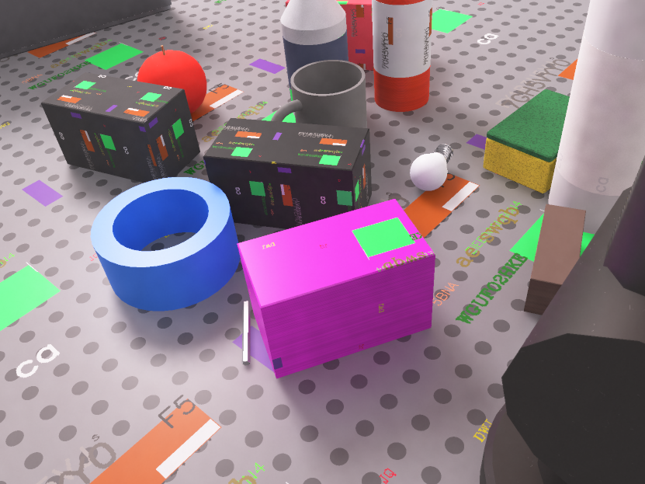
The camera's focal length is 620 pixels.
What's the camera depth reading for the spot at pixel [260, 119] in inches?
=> It's about 26.7 inches away.
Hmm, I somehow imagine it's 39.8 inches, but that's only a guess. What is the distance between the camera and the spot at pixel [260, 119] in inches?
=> The spot at pixel [260, 119] sits about 26.7 inches away.
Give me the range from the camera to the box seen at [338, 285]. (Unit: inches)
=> It's 15 inches away.
